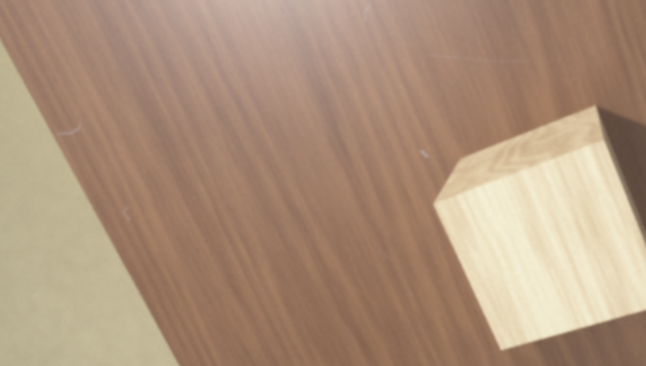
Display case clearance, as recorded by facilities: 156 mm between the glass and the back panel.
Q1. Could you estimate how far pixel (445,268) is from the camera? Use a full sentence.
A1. Pixel (445,268) is at a depth of 240 mm.

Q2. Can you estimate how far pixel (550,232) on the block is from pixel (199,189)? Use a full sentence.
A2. Between pixel (550,232) on the block and pixel (199,189), the distance is 150 mm.

